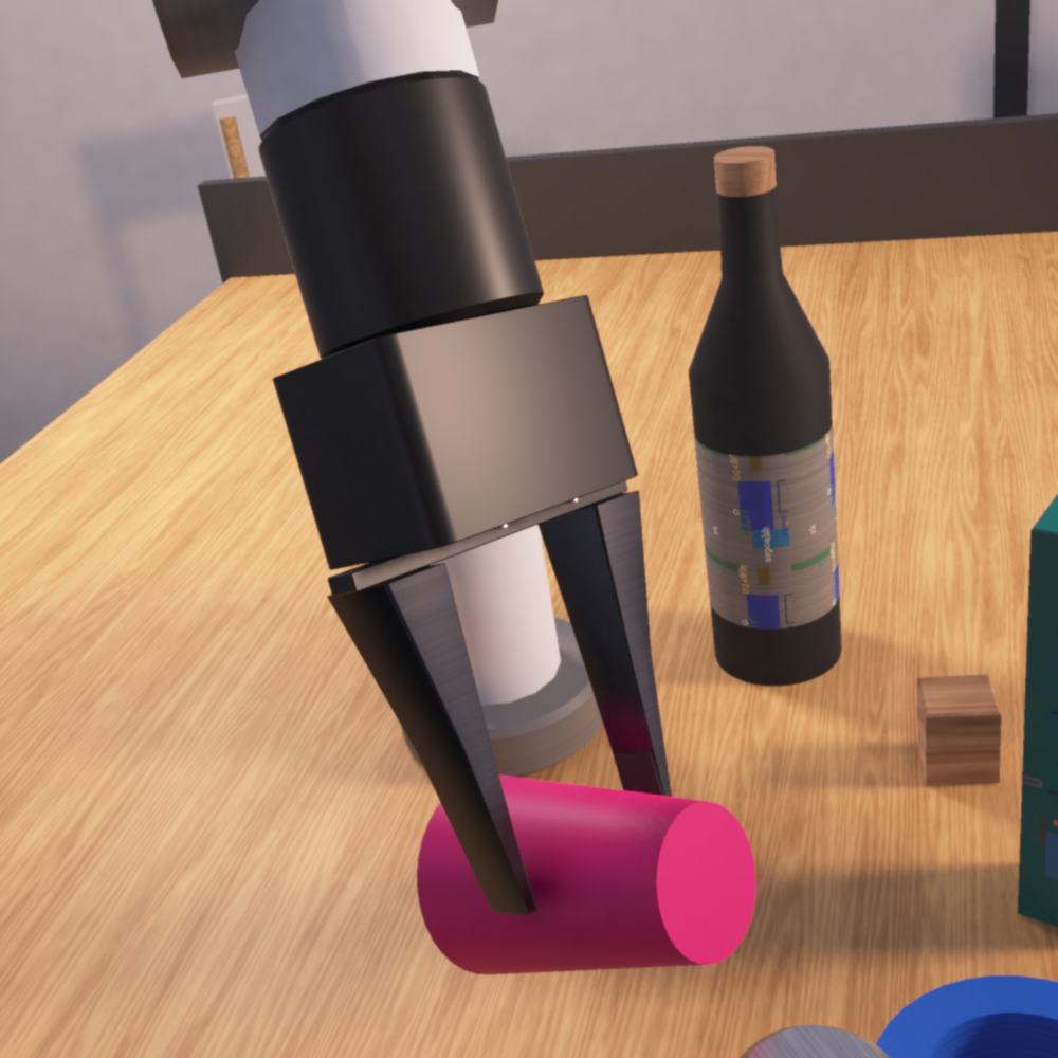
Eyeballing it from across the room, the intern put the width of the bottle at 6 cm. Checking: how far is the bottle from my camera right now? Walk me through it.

True size: about 7.4 cm
Edge pixels: (693, 419), (831, 413)
Size in pixels = sqrt((831 - 693)^2 + (419 - 413)^2) = 138 px
Focal length: about 1400 px
Distance from the camera = focal length * true size / size in pixels = 1400 * 7.4 / 138 = 75.1 cm
